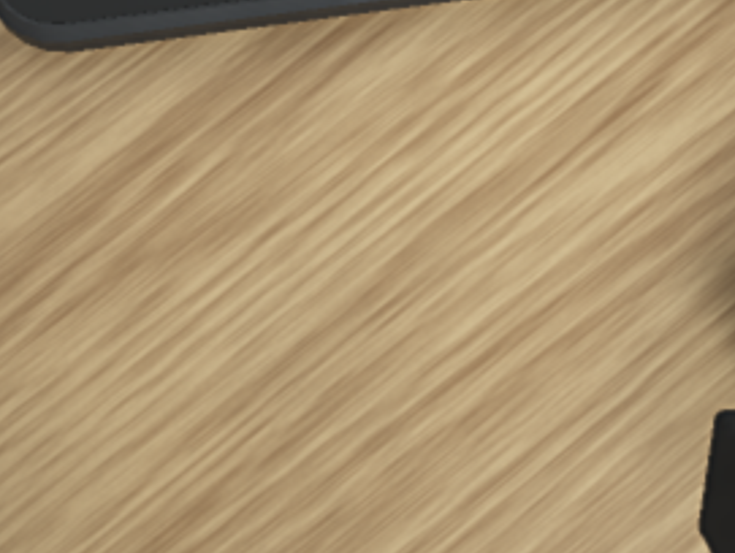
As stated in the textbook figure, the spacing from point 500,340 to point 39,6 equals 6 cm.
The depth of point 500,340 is 14 cm.
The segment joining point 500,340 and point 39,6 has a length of 6 cm.
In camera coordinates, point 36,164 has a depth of 13 cm.
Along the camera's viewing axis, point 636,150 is 14 cm out.
